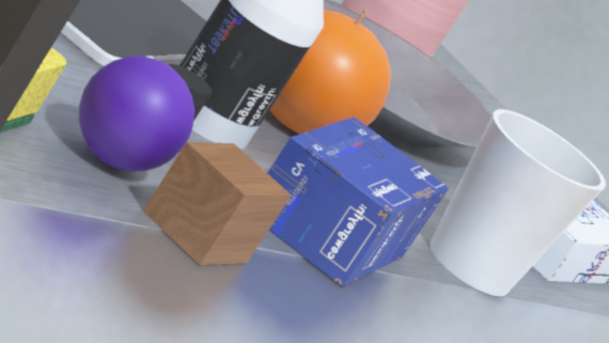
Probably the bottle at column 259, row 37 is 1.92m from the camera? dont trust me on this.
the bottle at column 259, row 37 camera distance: 1.47m
